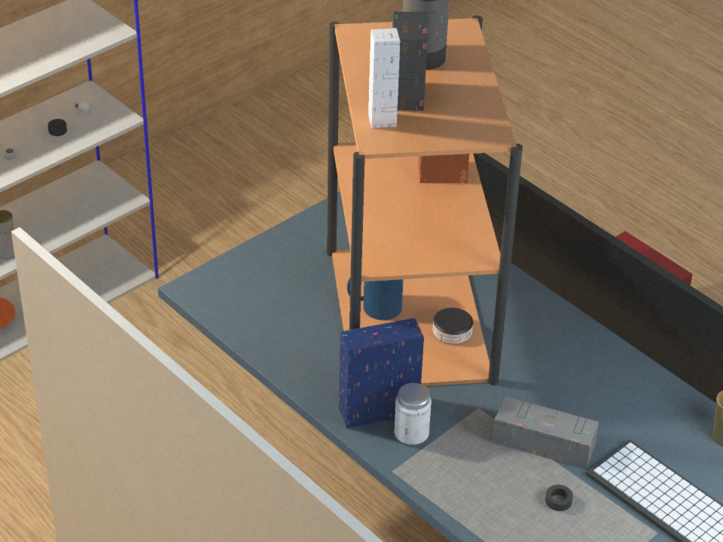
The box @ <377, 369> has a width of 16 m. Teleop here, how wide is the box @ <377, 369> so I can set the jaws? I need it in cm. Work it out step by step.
16 m can't be right, so I'll go by the picture.
Depth ≈ 333.2 cm
Opposite edges: (340, 380), (422, 365)
Size in the image = sqrt((422 - 340)^2 + (380 - 365)^2) = 83 px
Focal length ≈ 1690 px
Physical size = depth * size in the image / focal length = 333.2 * 83 / 1690 = 16.4 cm
